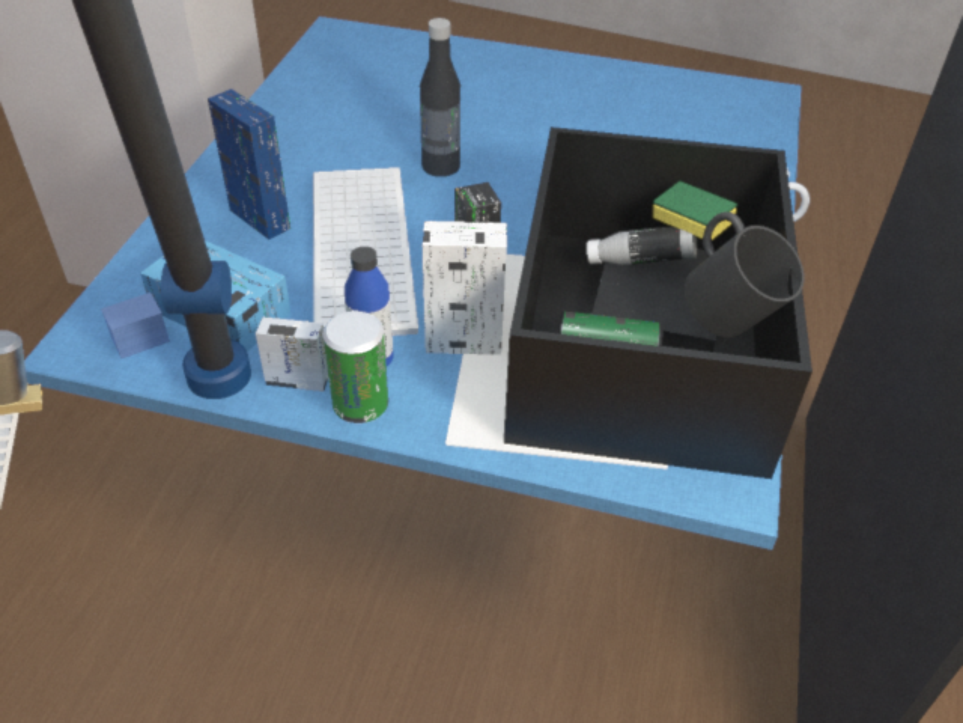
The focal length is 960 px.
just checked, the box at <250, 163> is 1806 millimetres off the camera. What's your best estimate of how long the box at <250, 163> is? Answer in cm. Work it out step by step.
Distance ≈ 180.6 cm (from the question)
Edge pixels: (237, 92), (266, 237)
Apparent span = √((266 - 237)² + (237 - 92)²) = 148 px
Actual span = distance × apparent span / focal length = 180.6 × 148 / 960 = 27.8 cm
